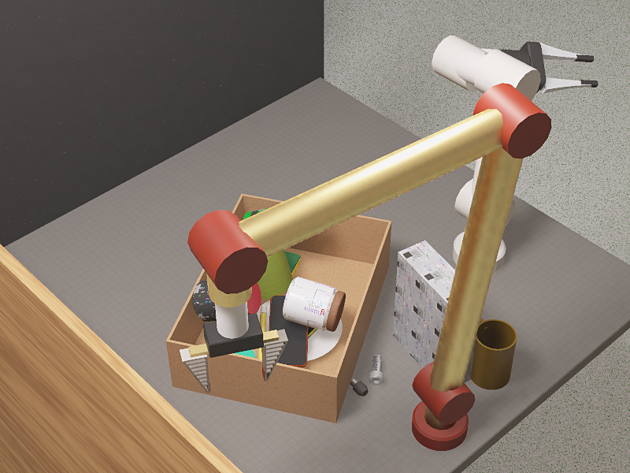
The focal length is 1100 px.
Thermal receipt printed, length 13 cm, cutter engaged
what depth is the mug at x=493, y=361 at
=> Approximately 189 cm.
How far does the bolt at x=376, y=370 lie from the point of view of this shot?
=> Approximately 194 cm.
